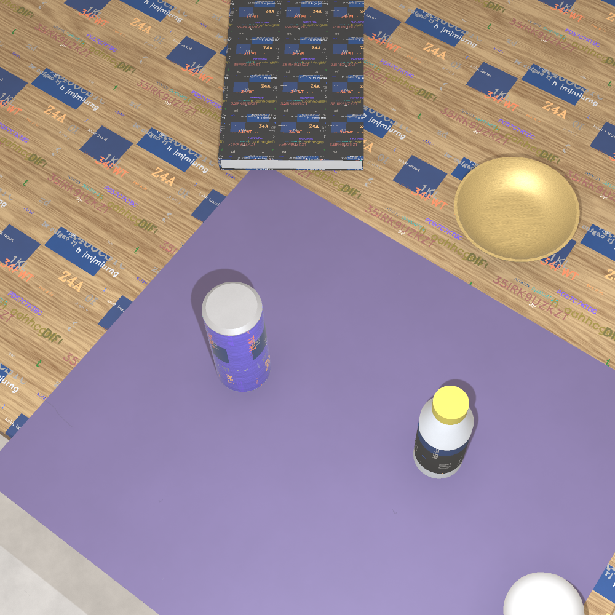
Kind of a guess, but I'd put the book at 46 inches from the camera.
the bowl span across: 5 inches
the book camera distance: 45.7 inches
